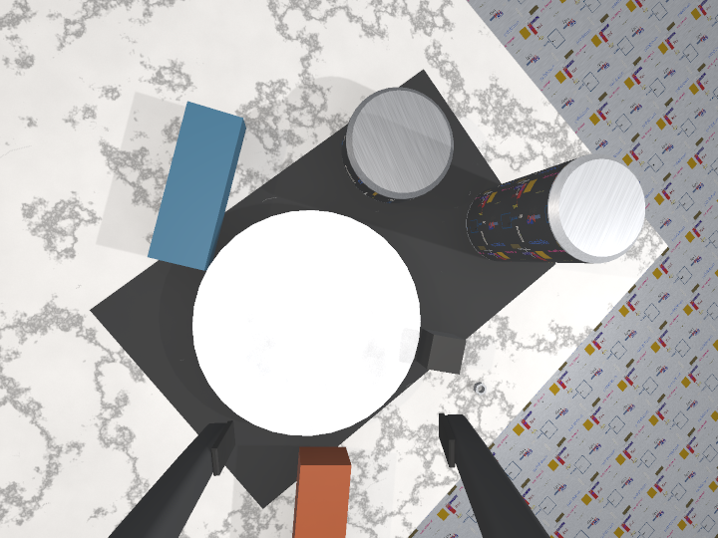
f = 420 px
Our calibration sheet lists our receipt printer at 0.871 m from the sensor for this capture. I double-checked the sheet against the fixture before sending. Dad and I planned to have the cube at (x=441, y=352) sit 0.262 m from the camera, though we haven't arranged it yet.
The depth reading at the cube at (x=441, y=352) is 0.331 m.
